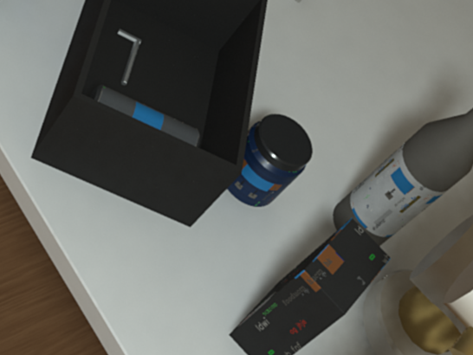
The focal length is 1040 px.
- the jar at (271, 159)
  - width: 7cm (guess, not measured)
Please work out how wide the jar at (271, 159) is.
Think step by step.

Distance from the camera ≈ 121.8 cm
Opposite edges: (247, 141), (290, 183)
Size in pixels = √((290 − 247)² + (183 − 141)²) = 60 px
Actual size = distance from the camera × size in pixels / focal length = 121.8 × 60 / 1040 = 7.0 cm
